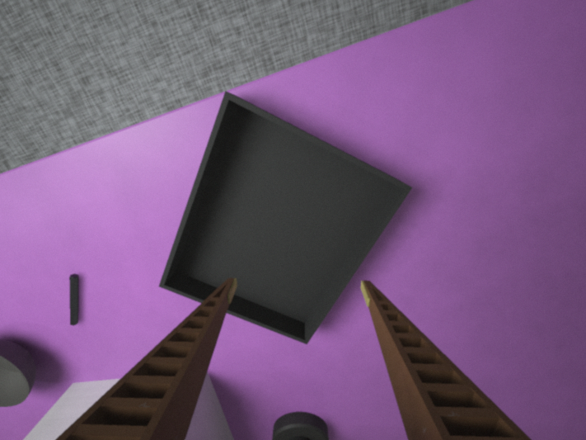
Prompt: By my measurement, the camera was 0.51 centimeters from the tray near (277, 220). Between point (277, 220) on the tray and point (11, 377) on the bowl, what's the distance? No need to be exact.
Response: approx. 47 centimeters

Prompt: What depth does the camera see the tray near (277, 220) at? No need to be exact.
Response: 0.51 centimeters can't be right. It looks like about 28 centimeters.

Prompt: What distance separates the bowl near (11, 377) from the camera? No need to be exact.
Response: approx. 37 centimeters

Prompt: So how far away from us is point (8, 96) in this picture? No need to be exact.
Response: approx. 84 centimeters

